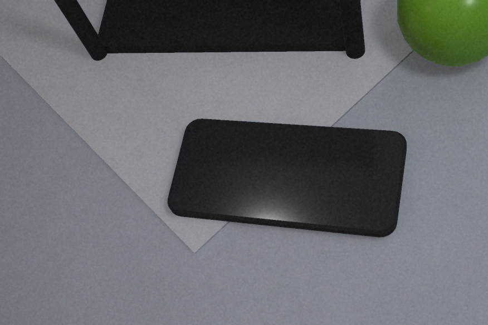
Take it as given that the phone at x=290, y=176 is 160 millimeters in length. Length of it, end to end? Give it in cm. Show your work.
Real span = 16.0 cm (given)
Answer: 16.0 cm
